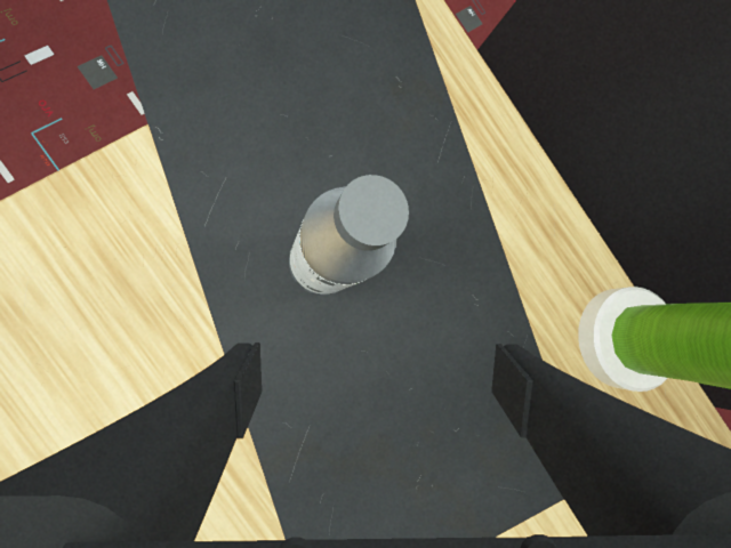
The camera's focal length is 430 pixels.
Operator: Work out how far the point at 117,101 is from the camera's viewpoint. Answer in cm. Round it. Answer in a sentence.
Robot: I'd say 89 cm.
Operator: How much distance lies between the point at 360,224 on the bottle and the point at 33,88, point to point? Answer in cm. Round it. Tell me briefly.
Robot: About 100 cm, straight-line.
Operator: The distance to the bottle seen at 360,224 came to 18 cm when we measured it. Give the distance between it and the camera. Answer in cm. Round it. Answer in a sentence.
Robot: That's given as 18 cm.
